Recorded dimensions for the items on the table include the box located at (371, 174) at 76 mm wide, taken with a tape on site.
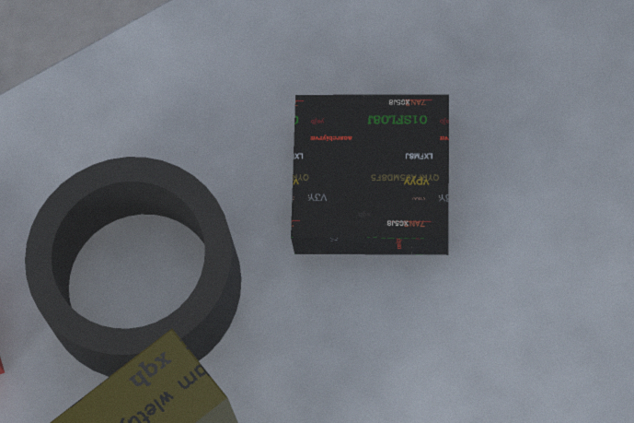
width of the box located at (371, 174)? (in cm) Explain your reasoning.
Real span ≈ 7.6 cm, as given
No estimate is needed, so the answer is 7.6 cm.
